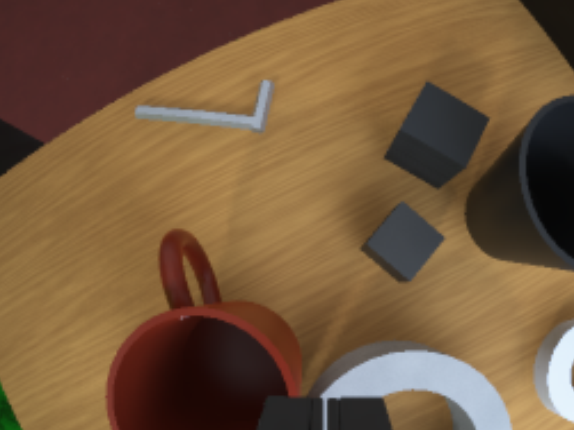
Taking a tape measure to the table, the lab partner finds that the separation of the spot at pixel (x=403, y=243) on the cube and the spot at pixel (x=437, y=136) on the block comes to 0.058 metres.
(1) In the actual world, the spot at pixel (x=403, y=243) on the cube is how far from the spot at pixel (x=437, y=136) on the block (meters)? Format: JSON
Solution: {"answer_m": 0.058}
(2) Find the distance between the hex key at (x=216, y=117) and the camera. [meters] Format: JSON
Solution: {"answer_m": 0.269}
